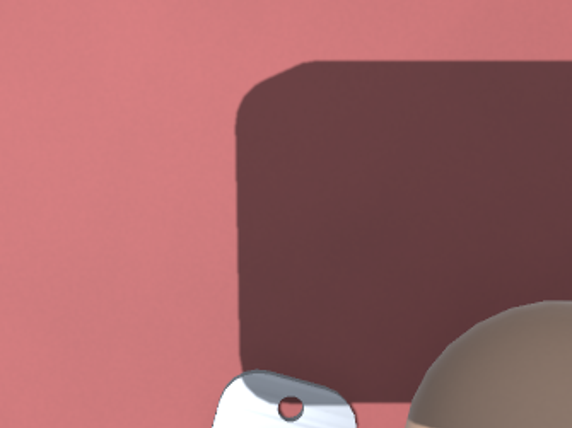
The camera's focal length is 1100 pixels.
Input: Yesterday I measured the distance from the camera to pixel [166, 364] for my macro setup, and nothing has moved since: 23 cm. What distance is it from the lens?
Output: 23 cm
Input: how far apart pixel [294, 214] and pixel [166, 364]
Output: 4.2 cm
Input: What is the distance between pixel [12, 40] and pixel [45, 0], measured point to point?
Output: 1 cm
